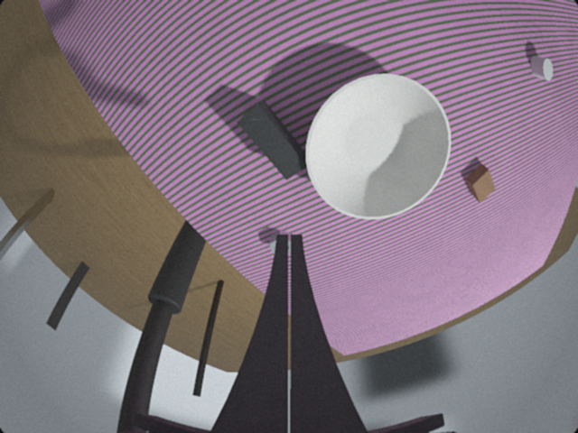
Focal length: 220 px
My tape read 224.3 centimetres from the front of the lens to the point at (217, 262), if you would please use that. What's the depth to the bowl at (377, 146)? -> Approximately 28.3 centimetres
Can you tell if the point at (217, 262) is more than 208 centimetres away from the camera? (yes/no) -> Yes
